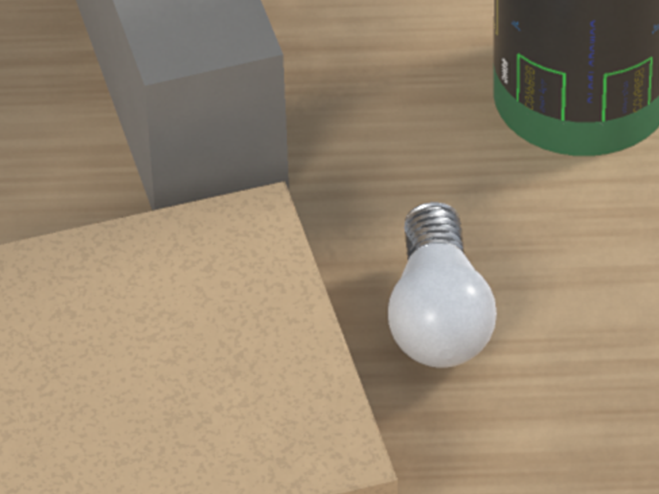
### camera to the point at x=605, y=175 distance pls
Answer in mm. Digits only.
1167

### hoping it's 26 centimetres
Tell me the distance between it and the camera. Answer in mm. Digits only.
1167

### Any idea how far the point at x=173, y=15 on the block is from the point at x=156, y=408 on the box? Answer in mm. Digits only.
130

